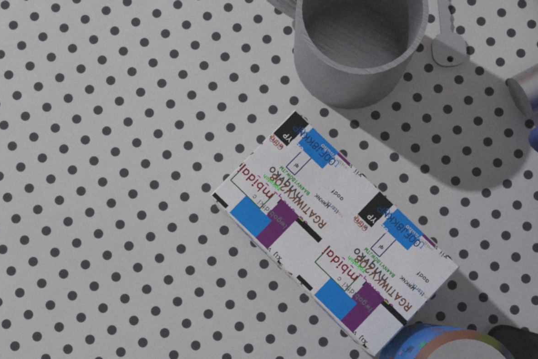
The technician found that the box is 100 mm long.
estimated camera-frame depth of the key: 491 mm
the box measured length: 100 mm
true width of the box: 55 mm
